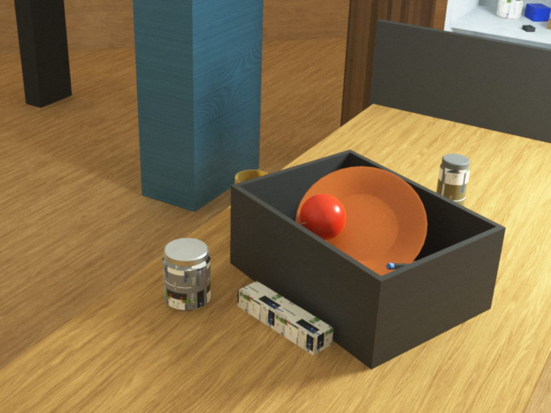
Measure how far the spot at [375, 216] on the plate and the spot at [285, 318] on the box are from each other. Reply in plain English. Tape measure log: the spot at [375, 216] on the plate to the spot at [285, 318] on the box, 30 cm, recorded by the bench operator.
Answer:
I get 30 cm.
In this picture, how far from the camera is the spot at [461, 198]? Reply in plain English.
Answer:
The depth is 201 cm.
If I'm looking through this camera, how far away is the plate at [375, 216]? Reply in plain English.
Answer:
That's 173 cm.
